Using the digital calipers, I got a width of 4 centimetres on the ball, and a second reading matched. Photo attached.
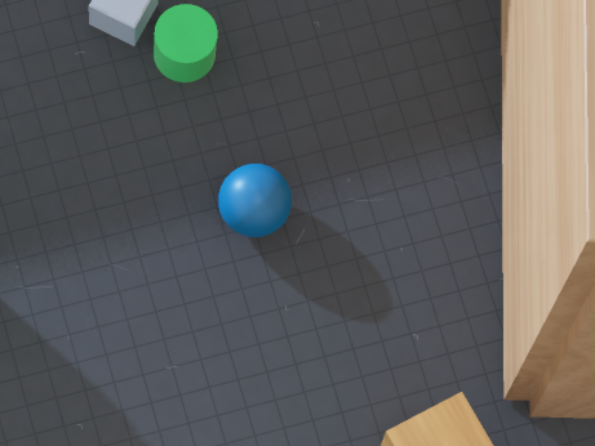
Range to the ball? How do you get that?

True size = 4.0 cm (your figure)
Edges: (218, 200), (291, 200)
Size in pixels = 291 - 218 = 73 px
Focal length ≈ 2920 px
Distance from the camera = focal length · true size / size in pixels = 2920 · 4.0 / 73 = 160.0 cm
